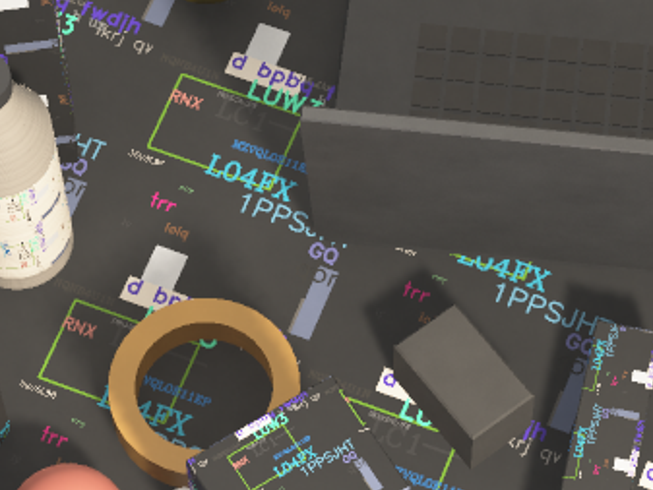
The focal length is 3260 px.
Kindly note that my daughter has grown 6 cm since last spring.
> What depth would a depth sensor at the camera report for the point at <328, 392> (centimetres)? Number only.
163
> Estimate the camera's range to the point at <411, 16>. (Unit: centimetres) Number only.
190
